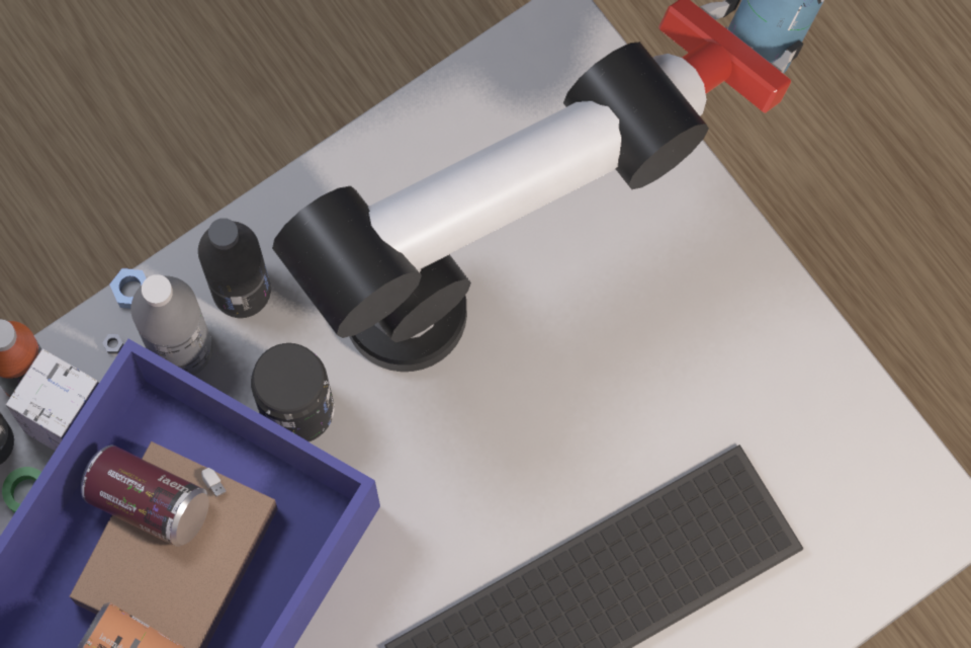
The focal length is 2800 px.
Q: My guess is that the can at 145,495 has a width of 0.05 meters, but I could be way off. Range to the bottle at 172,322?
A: 2.87 meters
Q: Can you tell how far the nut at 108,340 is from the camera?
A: 3.03 meters
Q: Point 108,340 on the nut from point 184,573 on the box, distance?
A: 0.28 meters
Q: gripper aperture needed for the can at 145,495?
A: 0.07 meters
